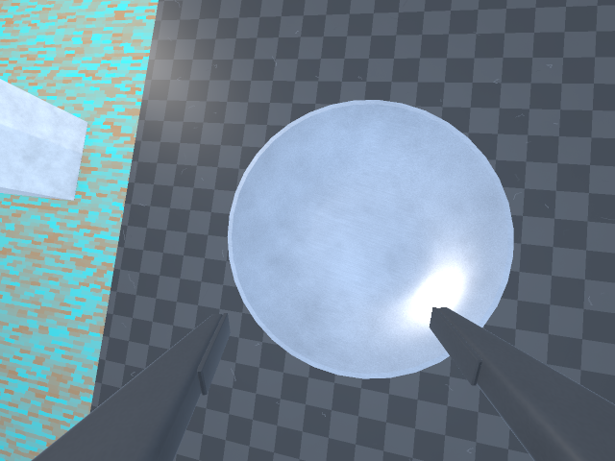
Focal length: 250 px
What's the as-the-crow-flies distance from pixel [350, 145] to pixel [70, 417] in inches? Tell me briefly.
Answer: Around 73.9 inches, point to point.
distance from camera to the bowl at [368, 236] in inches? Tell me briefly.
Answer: About 7.7 inches from the camera.
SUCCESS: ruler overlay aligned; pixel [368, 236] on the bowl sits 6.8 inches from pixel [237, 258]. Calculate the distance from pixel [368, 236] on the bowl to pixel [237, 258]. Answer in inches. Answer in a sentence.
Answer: It comes to 6.8 inches.
